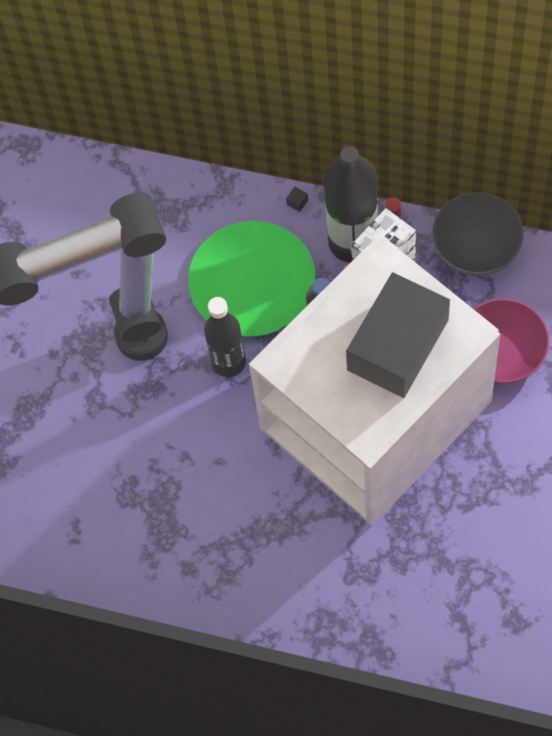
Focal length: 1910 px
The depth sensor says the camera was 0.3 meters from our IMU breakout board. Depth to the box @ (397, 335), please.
around 2.89 meters
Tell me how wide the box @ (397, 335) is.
around 0.11 meters
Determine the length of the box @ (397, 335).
around 0.17 meters
